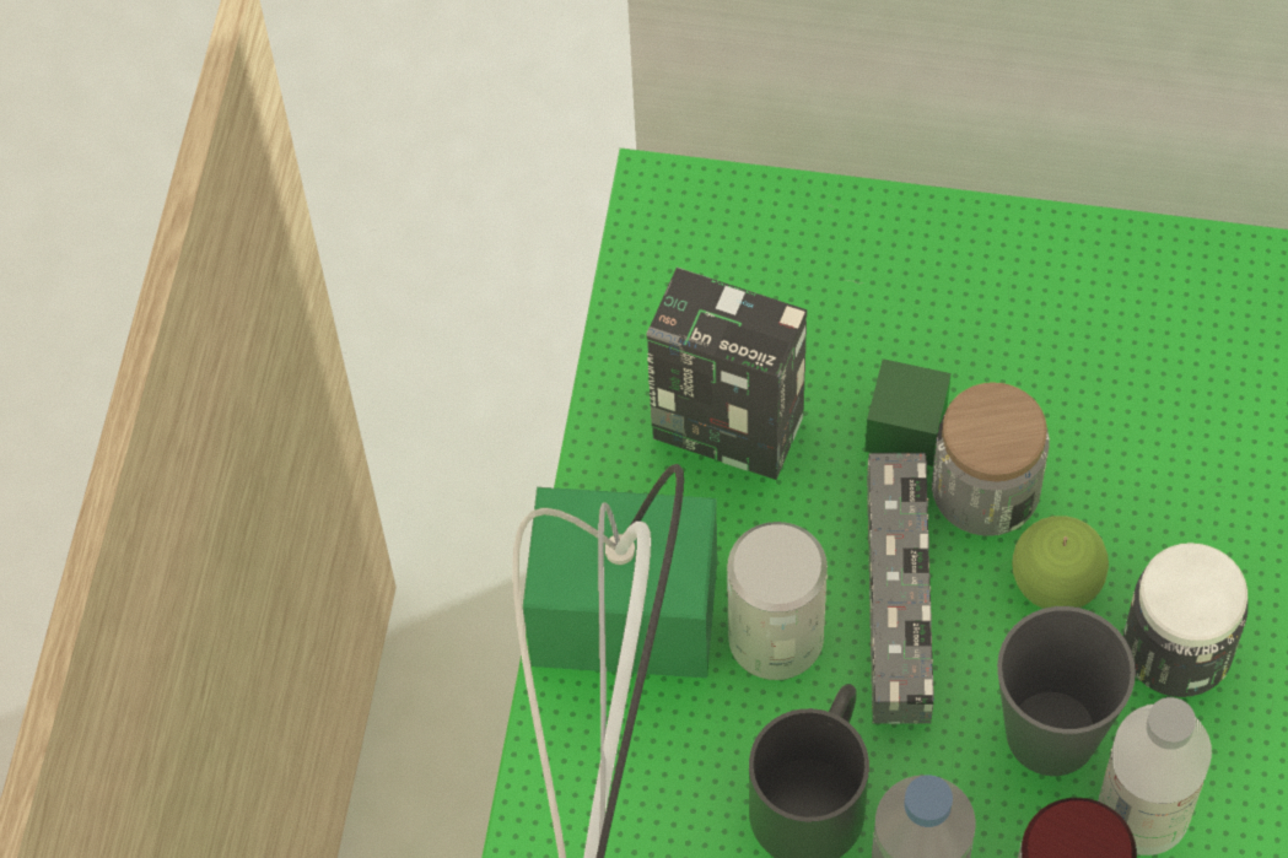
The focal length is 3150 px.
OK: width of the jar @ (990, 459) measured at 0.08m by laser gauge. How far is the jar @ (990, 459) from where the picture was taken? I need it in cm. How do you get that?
Real size ≈ 8.0 cm (given)
Endpoints: (936, 451), (1045, 466)
Size in the image = √((1045 − 936)² + (466 − 451)²) = 110 px
Distance = focal length × real size / size in the image = 3150 × 8.0 / 110 = 229.1 cm
